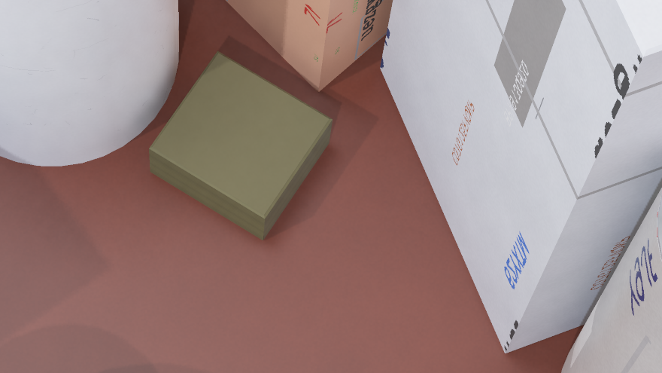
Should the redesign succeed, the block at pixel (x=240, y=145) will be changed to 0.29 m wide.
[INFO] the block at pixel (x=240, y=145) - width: 0.04 m.
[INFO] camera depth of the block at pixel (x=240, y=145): 0.56 m.
